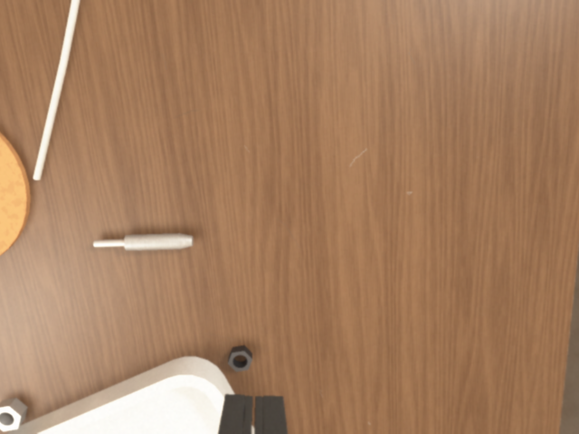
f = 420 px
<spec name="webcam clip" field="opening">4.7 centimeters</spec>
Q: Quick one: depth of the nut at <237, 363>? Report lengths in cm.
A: 25.1 centimeters.
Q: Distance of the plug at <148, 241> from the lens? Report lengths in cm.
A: 22.2 centimeters.
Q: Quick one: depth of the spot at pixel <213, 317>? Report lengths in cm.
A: 24.5 centimeters.
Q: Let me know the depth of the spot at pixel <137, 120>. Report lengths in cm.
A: 21.4 centimeters.
